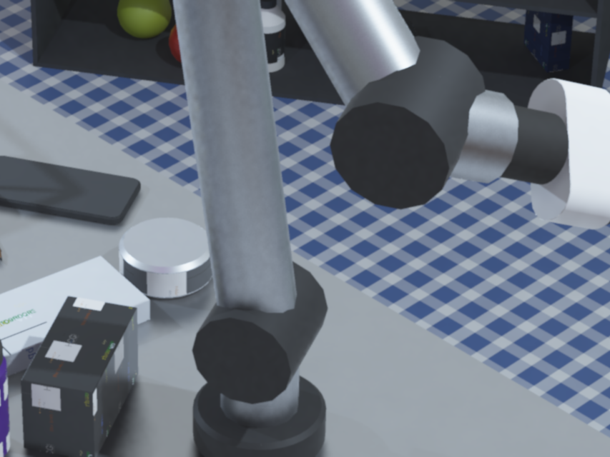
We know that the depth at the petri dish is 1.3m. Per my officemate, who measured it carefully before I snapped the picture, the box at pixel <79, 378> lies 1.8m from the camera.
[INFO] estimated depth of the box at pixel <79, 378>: 1.8m
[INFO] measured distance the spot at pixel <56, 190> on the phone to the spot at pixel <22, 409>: 0.3m
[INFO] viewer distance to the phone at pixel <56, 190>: 2.1m
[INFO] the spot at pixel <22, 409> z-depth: 1.8m
